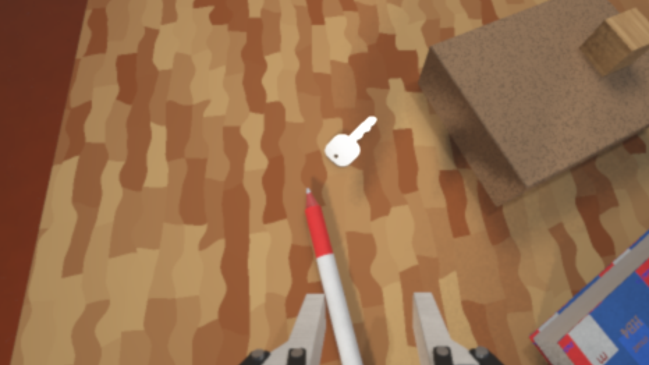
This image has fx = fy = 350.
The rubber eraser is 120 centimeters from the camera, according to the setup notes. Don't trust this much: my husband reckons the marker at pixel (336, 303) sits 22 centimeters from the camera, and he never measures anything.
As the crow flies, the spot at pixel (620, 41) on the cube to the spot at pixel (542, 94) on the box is 6 centimeters.
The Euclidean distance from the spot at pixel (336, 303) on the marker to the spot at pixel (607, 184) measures 23 centimeters.
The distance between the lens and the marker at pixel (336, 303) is 23 centimeters.
